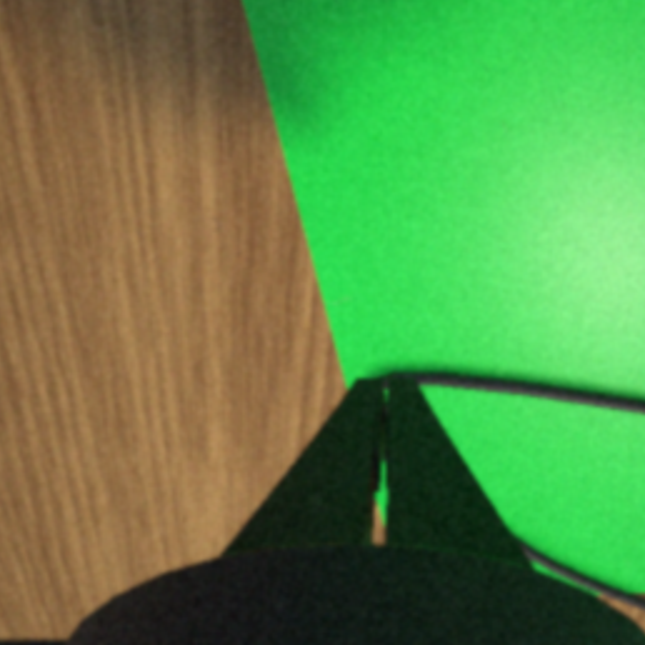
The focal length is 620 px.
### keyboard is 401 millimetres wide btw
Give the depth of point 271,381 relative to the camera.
218 millimetres

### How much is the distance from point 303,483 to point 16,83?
131 millimetres

